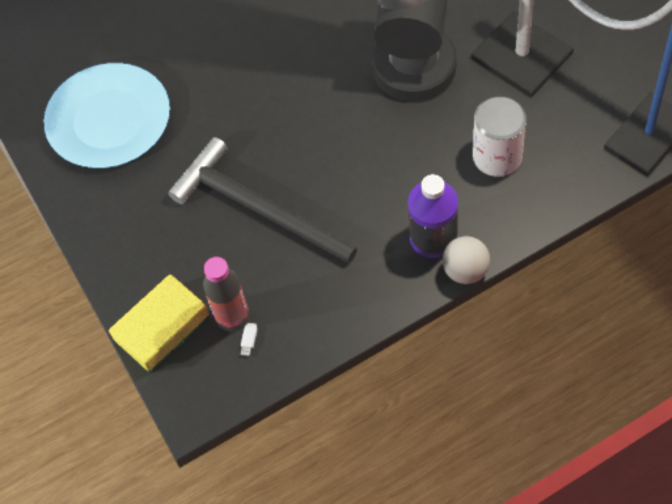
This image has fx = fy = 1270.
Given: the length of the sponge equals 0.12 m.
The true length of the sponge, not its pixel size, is 0.12 m.
